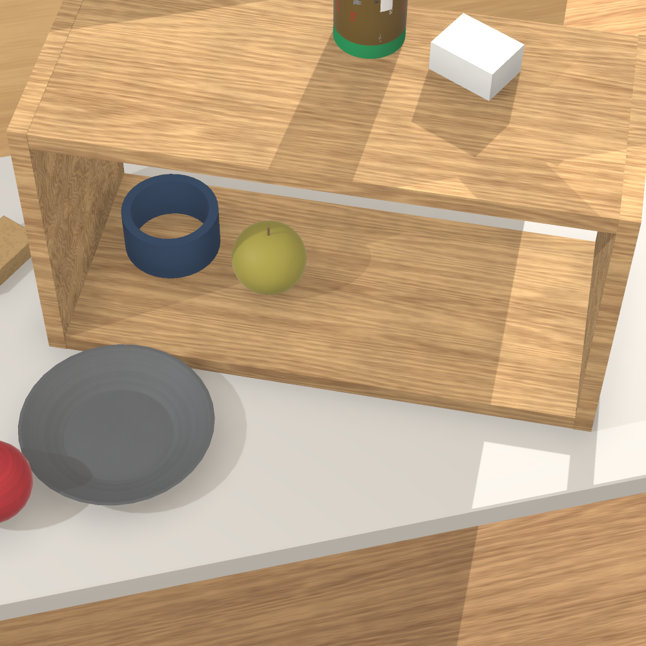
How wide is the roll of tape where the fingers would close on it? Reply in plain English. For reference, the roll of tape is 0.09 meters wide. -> The width across the roll of tape works out to 0.09 meters.
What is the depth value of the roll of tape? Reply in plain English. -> The camera sees the roll of tape at a depth of 1.61 meters.
